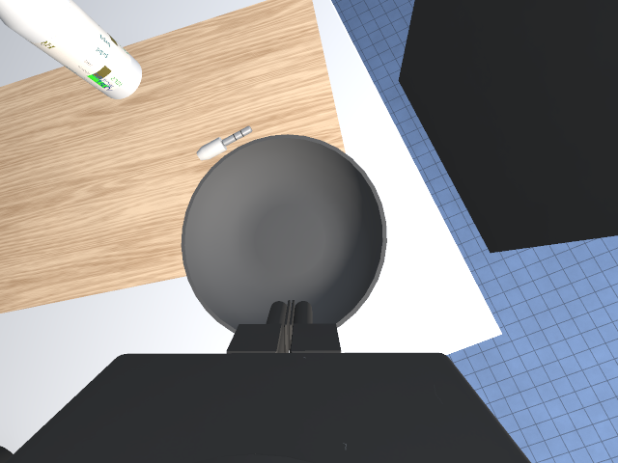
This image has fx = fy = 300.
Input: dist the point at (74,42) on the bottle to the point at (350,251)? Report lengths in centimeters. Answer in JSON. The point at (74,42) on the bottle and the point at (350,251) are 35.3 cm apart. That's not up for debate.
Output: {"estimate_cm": 35.3}
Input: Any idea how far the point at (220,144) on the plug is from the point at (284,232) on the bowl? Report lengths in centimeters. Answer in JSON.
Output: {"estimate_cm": 12.6}
